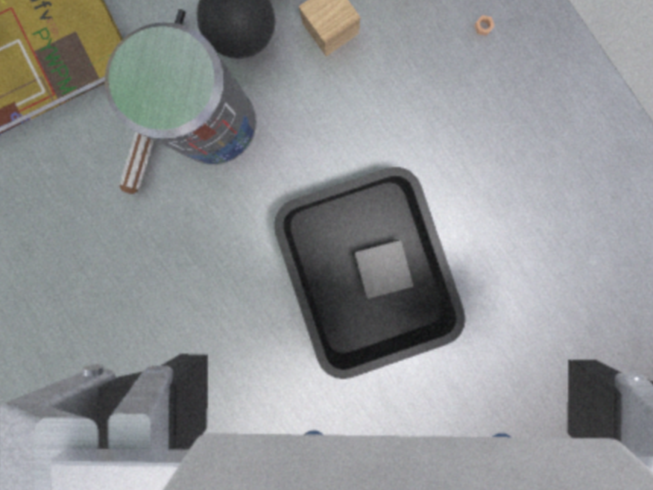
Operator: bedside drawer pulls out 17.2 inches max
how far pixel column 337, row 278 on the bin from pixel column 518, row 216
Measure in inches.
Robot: 5.9 inches.
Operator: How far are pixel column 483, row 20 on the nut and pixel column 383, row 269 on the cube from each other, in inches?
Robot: 8.4 inches.
